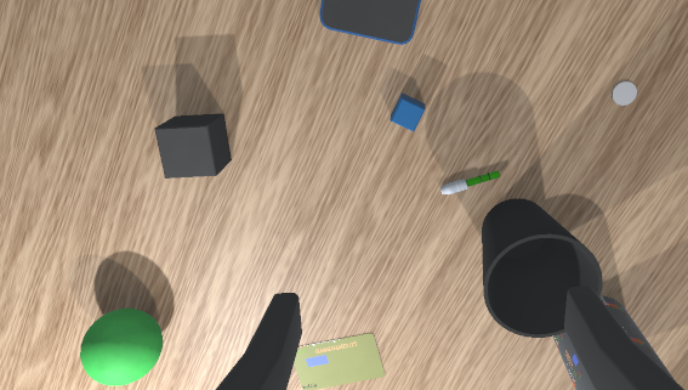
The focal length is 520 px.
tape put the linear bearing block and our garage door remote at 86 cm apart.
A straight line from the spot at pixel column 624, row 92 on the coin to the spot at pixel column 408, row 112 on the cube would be 18 cm long.
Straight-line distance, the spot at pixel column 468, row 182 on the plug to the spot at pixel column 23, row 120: 38 cm.
